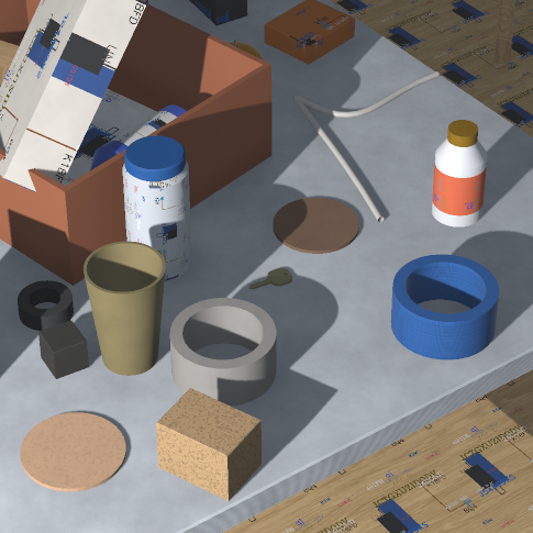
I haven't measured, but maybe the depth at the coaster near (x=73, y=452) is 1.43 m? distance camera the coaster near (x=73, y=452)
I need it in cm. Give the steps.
True size: about 9.5 cm
Opposite edges: (21, 458), (125, 445)
Size in the image = sqrt((125 - 21)^2 + (458 - 445)^2) = 105 px
Focal length: about 1850 px
Distance from the camera = focal length * true size / size in the image = 1850 * 9.5 / 105 = 167.4 cm
